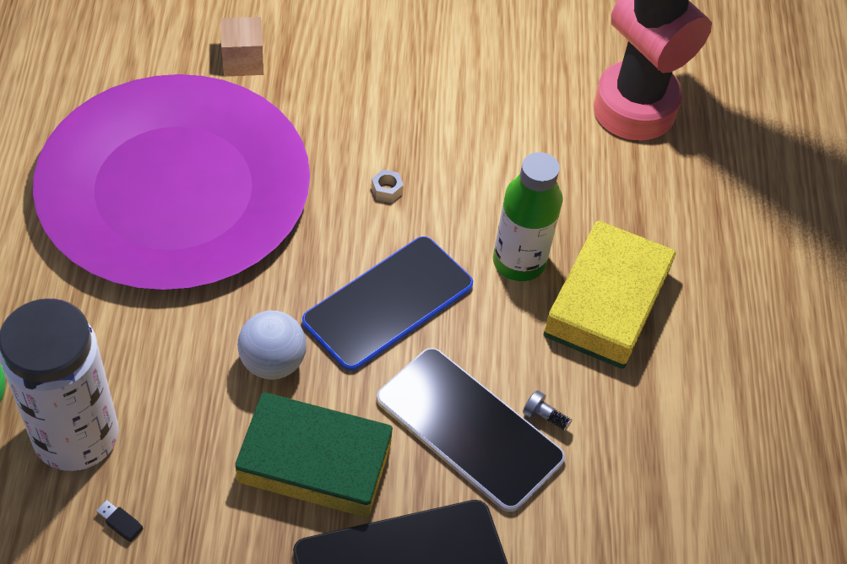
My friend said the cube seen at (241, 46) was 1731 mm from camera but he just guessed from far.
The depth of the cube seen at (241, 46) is 1240 mm.
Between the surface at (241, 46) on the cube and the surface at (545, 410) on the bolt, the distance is 461 mm.
